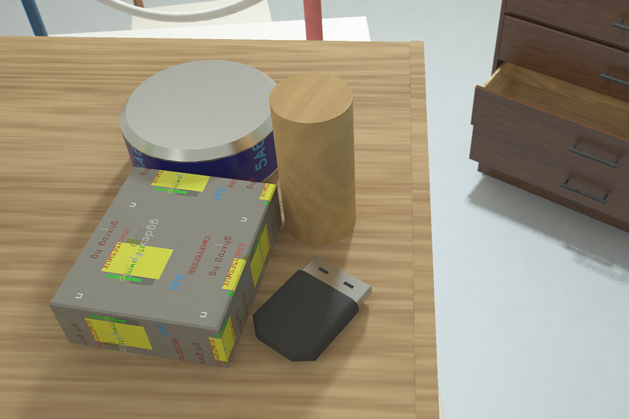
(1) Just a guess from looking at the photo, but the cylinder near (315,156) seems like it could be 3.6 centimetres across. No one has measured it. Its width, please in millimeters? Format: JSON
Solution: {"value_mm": 34}
